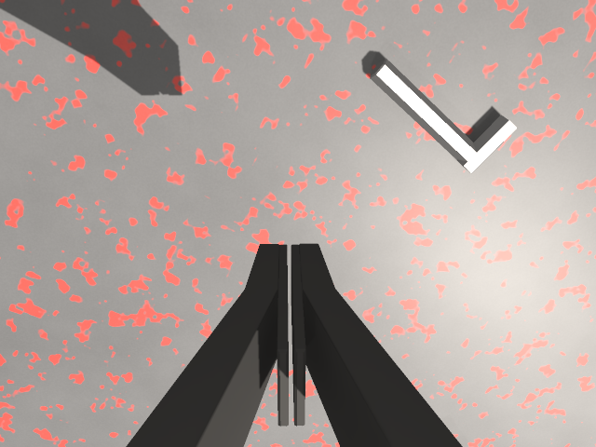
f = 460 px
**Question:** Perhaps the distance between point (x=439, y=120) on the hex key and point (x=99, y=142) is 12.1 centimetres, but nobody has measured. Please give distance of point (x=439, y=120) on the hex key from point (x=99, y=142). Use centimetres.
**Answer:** 13 centimetres

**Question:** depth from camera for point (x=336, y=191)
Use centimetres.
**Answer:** 19.2 centimetres

